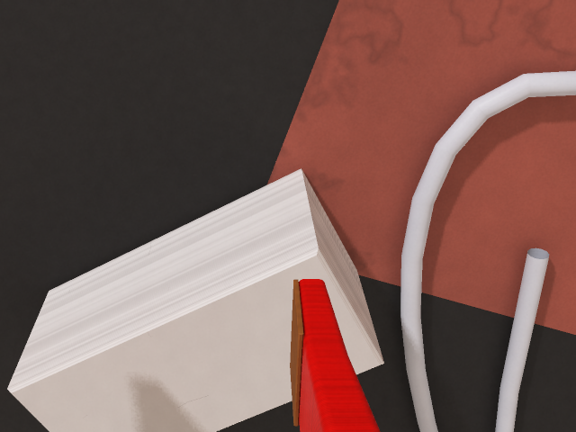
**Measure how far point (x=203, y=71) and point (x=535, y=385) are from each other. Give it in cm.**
17 cm

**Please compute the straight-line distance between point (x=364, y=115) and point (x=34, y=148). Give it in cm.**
9.7 cm

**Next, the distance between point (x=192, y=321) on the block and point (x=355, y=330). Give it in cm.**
4.2 cm

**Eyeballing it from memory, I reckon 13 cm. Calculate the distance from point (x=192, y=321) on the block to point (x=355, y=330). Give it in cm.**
4.2 cm

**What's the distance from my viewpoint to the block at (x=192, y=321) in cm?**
16.2 cm

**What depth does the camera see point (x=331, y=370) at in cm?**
10.1 cm

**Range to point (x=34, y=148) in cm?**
18.6 cm

